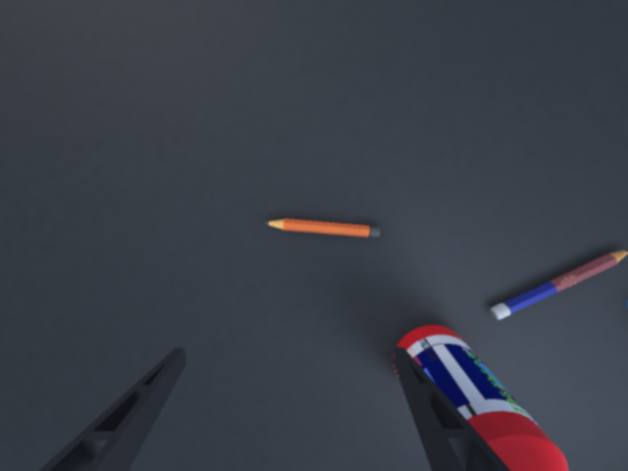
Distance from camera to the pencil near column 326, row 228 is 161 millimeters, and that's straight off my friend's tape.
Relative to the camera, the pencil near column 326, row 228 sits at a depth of 161 millimeters.
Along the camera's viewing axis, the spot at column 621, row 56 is 148 millimeters out.
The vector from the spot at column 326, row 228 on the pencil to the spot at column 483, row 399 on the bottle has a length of 110 millimeters.
